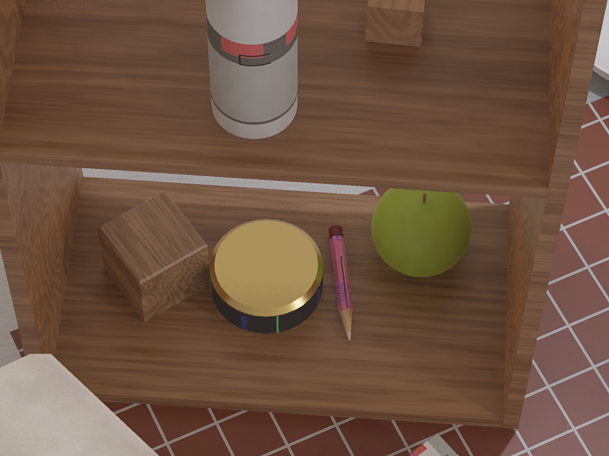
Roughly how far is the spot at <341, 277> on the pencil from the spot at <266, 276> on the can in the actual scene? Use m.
0.06m
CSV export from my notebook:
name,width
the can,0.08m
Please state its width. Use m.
0.08m
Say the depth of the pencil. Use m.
1.48m
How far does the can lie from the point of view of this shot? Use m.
1.45m
